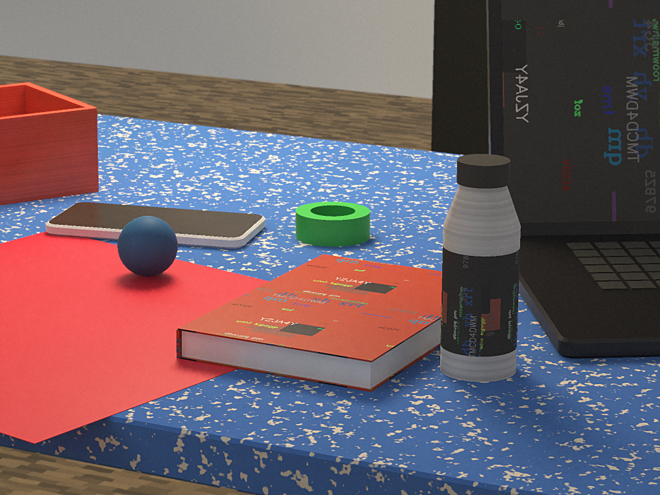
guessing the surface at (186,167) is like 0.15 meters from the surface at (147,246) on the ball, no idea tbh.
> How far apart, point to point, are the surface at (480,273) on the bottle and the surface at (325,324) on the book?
0.11 meters.
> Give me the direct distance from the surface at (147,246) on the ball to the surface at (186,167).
0.34 meters.
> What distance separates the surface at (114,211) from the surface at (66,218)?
0.04 meters.
